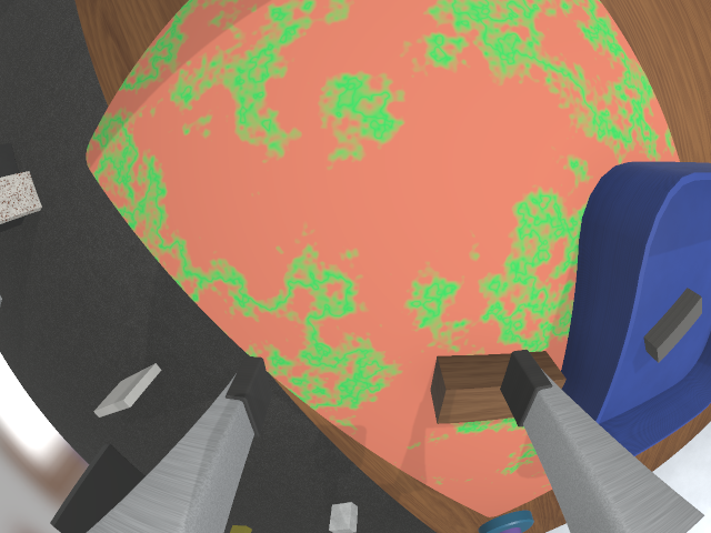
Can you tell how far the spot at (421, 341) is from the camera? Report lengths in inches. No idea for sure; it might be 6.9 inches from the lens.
7.8
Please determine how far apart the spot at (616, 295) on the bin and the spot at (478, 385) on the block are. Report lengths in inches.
4
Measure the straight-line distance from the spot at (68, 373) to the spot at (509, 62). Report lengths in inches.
109.8
